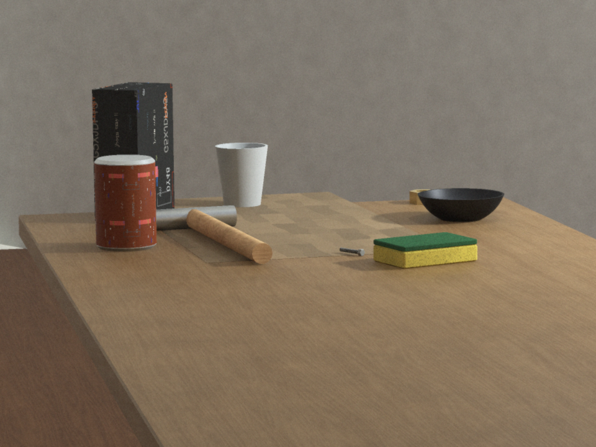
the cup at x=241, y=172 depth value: 311cm
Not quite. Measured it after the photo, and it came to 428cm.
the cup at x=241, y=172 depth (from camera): 428cm
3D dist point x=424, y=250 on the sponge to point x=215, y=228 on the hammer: 41cm
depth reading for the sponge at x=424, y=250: 362cm
